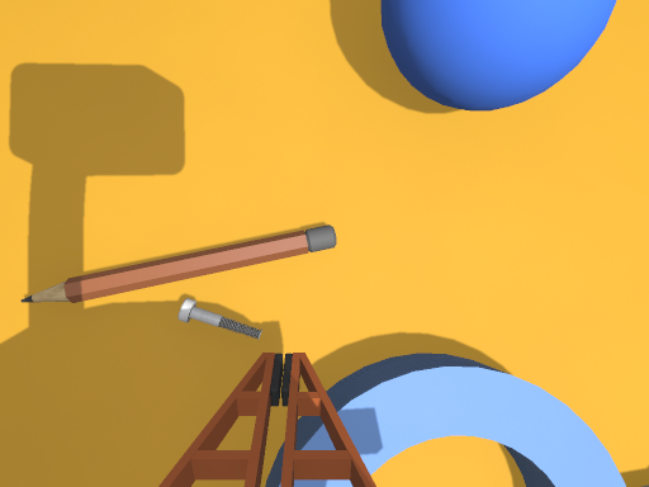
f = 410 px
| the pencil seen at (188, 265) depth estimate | 132 mm |
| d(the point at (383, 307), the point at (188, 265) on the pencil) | 68 mm |
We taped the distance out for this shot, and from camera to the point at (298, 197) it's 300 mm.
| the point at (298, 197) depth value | 300 mm |
